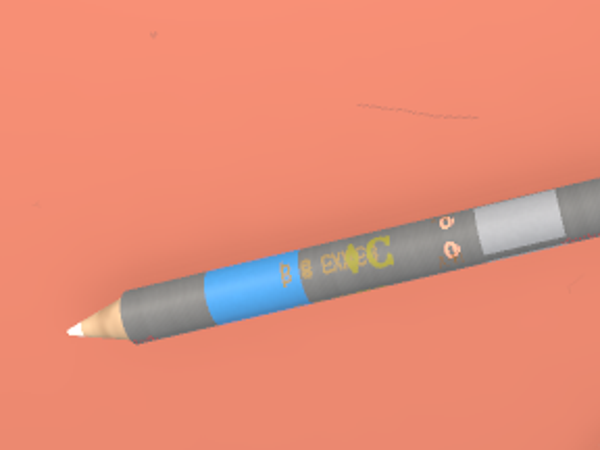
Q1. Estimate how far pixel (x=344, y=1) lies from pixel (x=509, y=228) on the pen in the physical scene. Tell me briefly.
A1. Approximately 44 mm.

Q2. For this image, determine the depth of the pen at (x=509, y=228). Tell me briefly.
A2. Approximately 180 mm.

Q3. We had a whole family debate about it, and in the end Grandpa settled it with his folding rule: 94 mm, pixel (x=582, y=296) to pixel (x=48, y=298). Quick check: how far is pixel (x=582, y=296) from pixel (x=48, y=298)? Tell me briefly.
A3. I get 94 mm.

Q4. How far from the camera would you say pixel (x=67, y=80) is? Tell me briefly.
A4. 186 mm.

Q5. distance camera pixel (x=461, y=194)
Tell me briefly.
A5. Depth: 189 mm.

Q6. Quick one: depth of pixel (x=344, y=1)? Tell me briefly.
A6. Depth: 175 mm.

